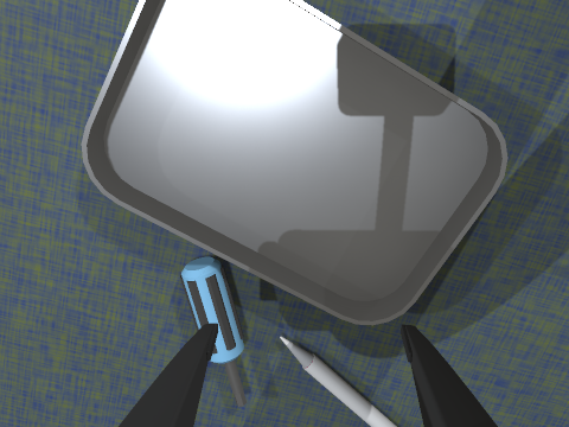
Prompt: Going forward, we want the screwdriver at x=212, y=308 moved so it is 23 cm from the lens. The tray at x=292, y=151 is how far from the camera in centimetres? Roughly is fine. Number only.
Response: 29

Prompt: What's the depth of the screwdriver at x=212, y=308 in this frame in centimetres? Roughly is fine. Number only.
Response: 30

